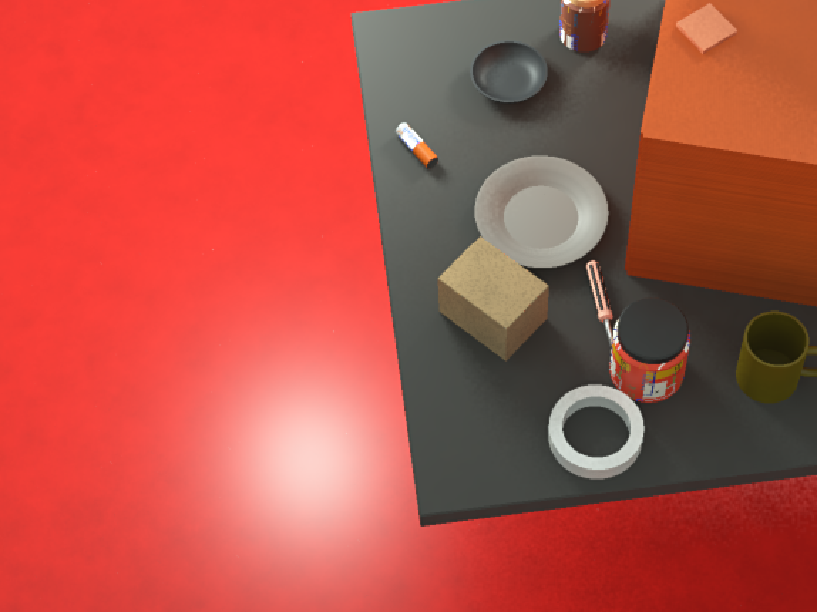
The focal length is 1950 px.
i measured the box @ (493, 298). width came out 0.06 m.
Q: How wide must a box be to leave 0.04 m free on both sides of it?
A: 0.14 m
